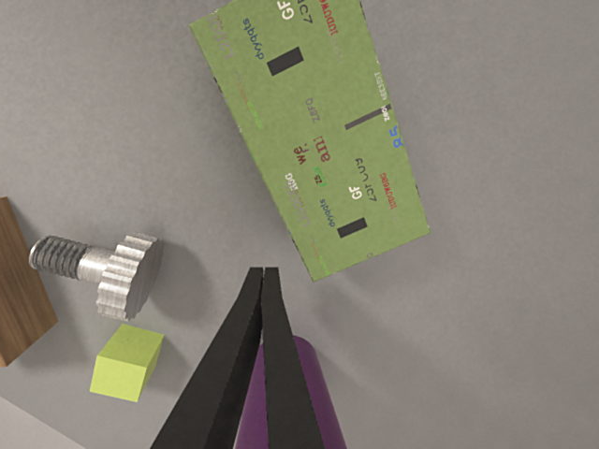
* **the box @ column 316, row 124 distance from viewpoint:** 10.4 cm
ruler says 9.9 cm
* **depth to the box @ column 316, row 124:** 9.9 cm
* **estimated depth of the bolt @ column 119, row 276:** 12.4 cm
